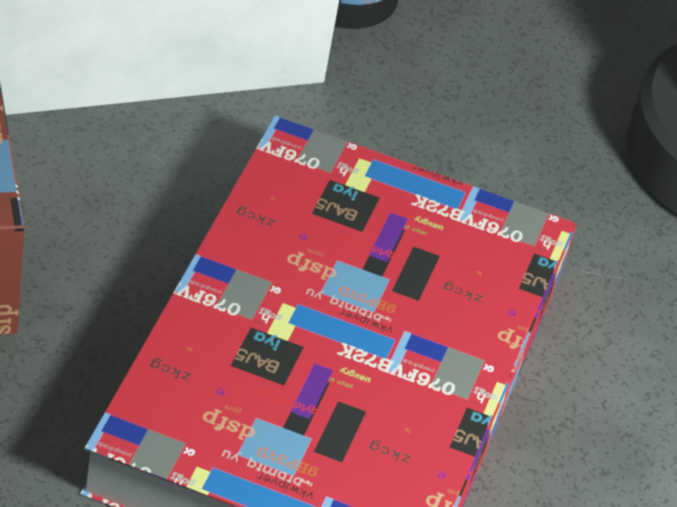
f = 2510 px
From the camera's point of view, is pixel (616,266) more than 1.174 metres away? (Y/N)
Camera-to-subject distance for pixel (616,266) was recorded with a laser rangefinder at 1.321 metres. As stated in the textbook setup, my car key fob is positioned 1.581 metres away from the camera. Y
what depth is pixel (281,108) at That's 1.367 metres.
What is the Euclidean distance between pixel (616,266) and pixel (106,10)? It comes to 0.299 metres.
